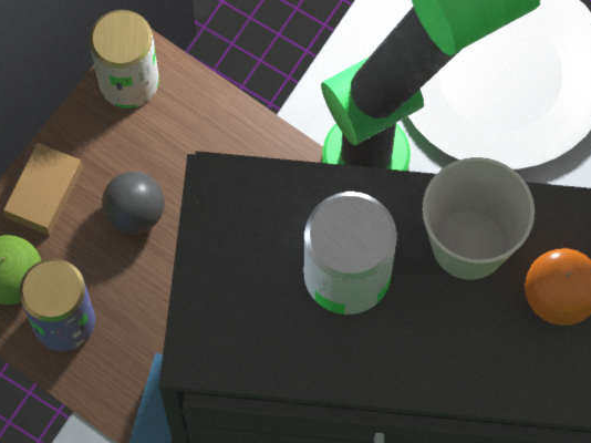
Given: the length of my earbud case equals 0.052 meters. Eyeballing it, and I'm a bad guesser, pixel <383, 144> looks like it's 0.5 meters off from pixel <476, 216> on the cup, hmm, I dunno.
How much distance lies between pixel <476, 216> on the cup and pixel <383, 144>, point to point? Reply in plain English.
In the real scene, pixel <476, 216> on the cup and pixel <383, 144> are separated by 0.37 meters, point to point.

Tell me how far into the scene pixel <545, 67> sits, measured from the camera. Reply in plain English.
Pixel <545, 67> is at a depth of 2.32 meters.

